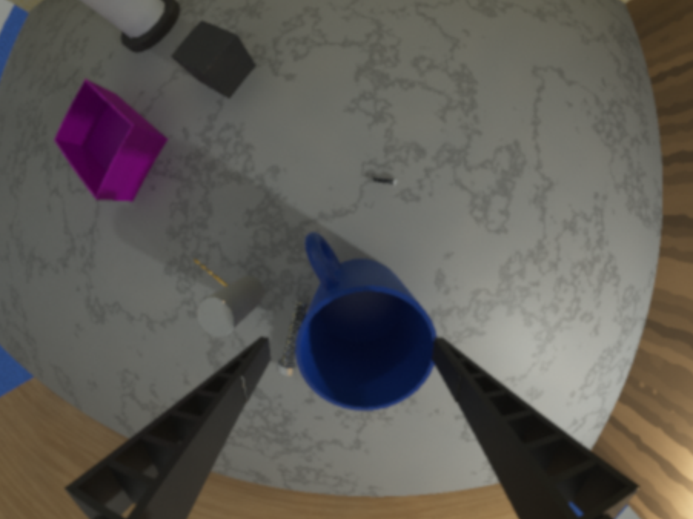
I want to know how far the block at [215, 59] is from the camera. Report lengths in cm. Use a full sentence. The z-distance from the camera to the block at [215, 59] is 17.8 cm.
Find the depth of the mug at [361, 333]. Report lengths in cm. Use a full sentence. The mug at [361, 333] has a depth from the camera of 26.7 cm.
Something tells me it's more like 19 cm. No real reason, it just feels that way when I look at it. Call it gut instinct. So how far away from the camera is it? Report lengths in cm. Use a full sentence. Along the camera's viewing axis, the mug at [361, 333] is 26.7 cm out.
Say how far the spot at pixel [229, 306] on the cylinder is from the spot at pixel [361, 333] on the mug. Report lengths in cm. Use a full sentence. Measured point to point, the spot at pixel [229, 306] on the cylinder and the spot at pixel [361, 333] on the mug are 13.1 cm apart.
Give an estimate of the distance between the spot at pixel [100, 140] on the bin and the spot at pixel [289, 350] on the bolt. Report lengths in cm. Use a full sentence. In the real scene, the spot at pixel [100, 140] on the bin and the spot at pixel [289, 350] on the bolt are separated by 34.8 cm, point to point.
